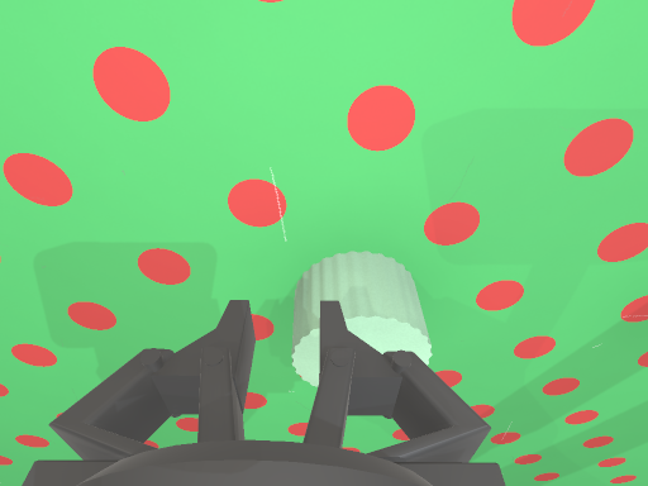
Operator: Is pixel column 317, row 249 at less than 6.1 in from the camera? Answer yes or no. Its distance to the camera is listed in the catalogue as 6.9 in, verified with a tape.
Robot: No
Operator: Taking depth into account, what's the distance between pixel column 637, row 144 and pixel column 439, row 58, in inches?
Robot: Around 3.4 in
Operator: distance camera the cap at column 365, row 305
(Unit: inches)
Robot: Around 6 in
